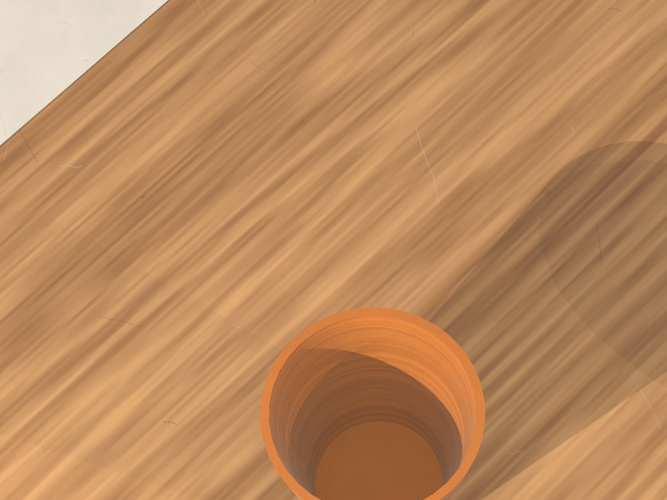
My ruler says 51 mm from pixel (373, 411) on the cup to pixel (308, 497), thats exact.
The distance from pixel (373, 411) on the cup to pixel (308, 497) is 51 mm.
